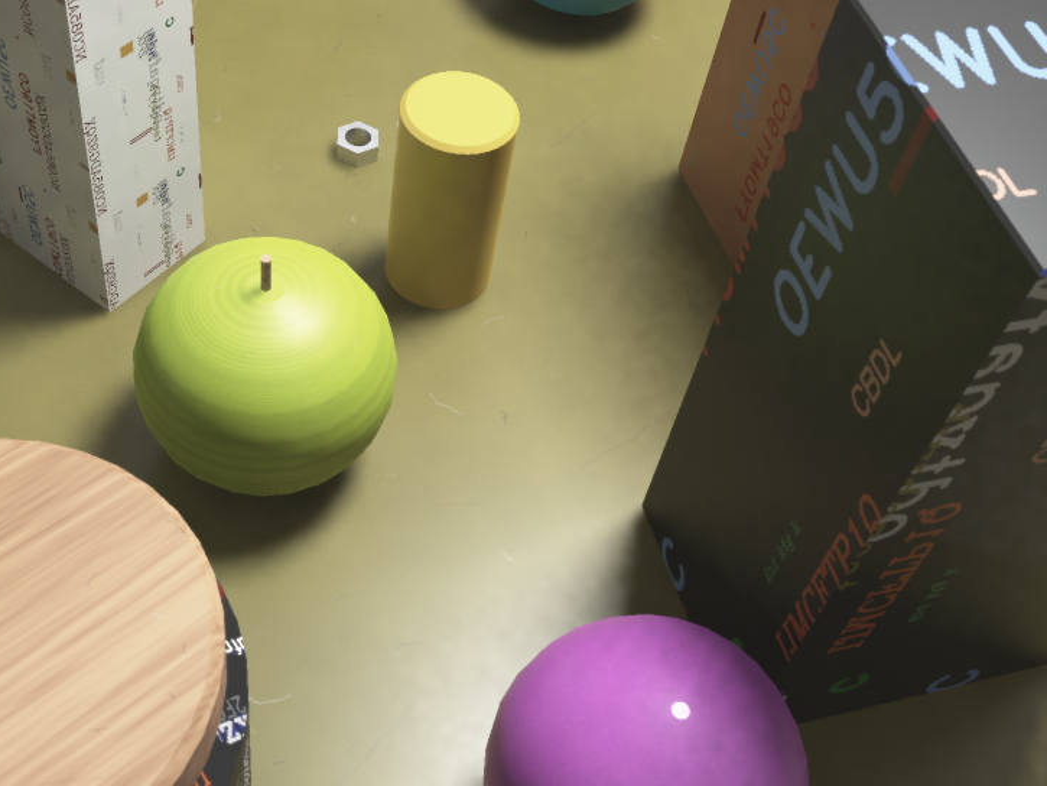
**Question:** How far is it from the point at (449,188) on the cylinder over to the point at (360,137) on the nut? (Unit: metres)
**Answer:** 0.087 meters.

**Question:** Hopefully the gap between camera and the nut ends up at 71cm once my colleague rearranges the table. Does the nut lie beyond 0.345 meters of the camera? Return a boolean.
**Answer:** True

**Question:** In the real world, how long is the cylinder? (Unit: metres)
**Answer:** 0.07 meters.

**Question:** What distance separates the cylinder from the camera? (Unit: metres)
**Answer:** 0.364 meters.

